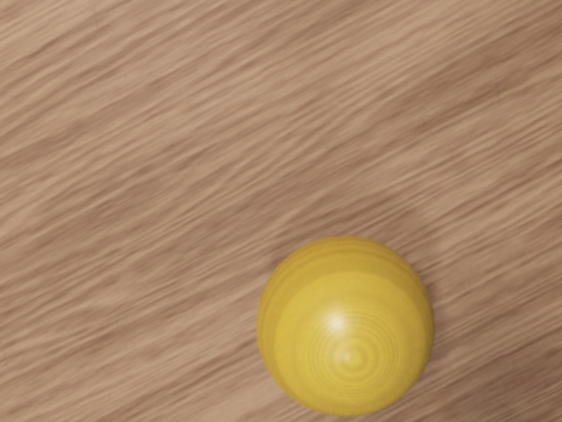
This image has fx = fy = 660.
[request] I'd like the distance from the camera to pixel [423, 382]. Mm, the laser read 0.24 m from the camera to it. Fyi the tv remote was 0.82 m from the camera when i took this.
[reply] 0.24 m.
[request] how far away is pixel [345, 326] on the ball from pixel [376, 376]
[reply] Roughly 0.017 m.
